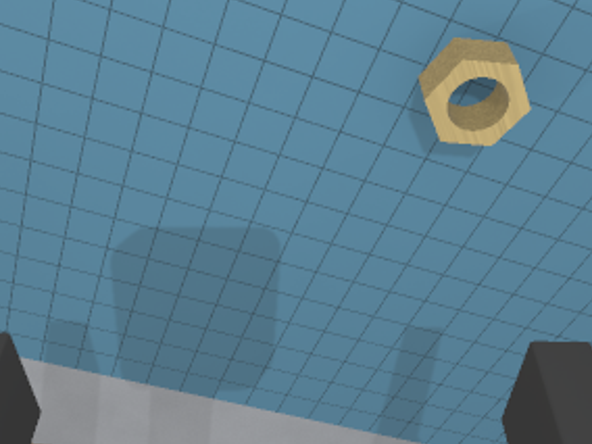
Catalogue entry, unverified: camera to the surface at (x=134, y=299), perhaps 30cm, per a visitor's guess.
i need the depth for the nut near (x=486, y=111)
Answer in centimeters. About 14.6cm.
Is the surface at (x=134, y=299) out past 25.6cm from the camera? No.
